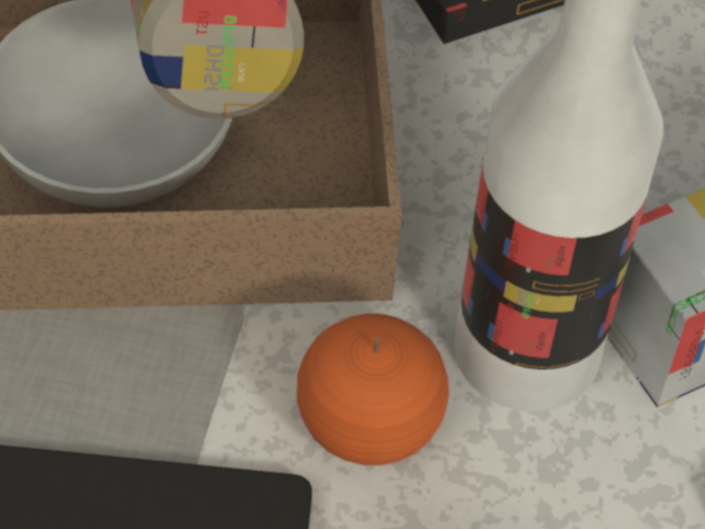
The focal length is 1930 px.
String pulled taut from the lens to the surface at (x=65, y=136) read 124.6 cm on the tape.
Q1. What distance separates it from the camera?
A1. 124.6 cm

